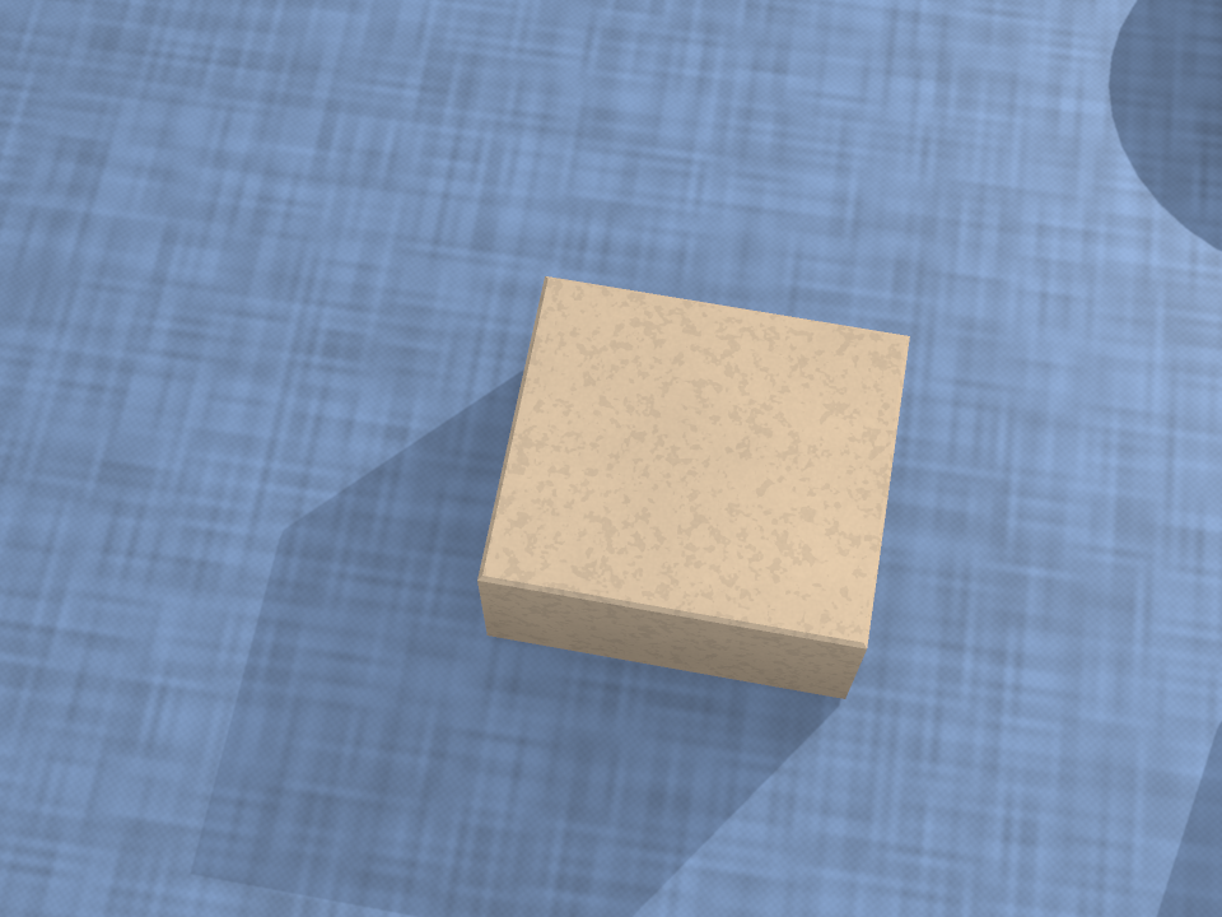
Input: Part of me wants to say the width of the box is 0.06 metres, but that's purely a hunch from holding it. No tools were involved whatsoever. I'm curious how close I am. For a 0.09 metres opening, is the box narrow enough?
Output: yes
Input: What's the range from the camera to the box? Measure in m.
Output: That's 0.35 metres.
